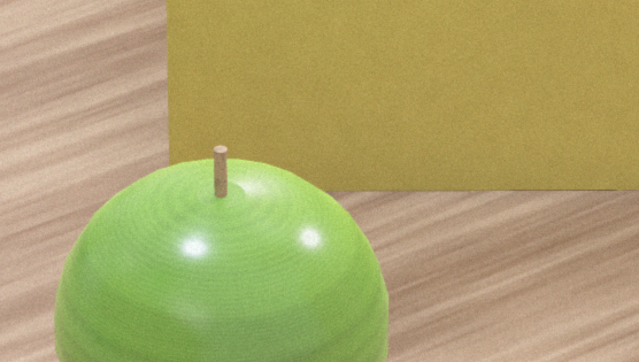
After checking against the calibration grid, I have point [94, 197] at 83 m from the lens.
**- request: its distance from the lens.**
About 82.6cm, going by the photo. Is 83 m a typo?

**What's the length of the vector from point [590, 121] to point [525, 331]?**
The distance is about 5.6cm.

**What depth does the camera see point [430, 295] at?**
Around 79.6cm.

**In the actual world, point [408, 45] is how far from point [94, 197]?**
Somewhere around 7.6cm.

